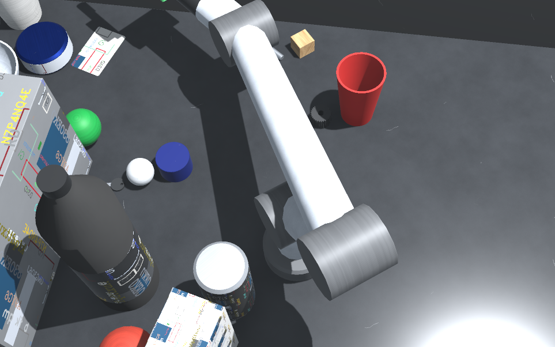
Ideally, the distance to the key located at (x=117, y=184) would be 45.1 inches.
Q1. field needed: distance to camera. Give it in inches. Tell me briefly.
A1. The camera is 39.4 inches from the key located at (x=117, y=184).

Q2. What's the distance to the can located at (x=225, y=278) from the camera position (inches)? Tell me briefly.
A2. Close to 31.7 inches.

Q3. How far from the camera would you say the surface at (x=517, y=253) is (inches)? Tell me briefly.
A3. 36.7 inches from the camera.

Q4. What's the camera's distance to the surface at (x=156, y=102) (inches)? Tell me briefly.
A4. Its depth is about 42 inches.

